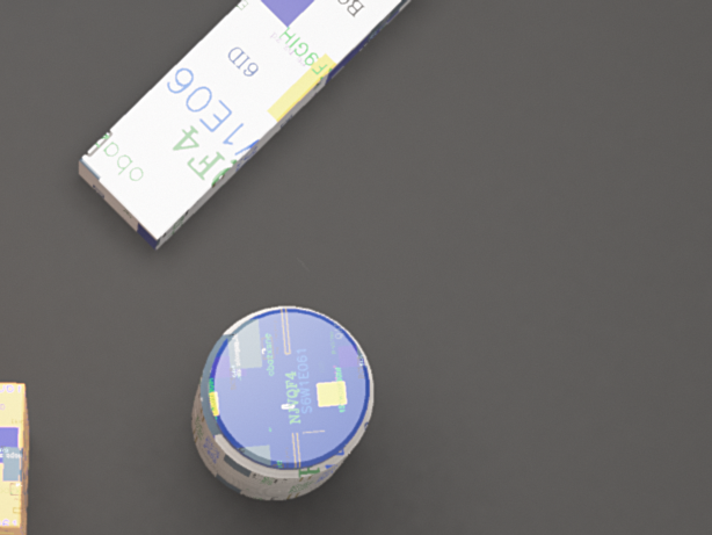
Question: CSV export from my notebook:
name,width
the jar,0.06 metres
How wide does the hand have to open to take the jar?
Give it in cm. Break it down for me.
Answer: True size = 6.0 cm (given)
So the width is 6.0 cm.
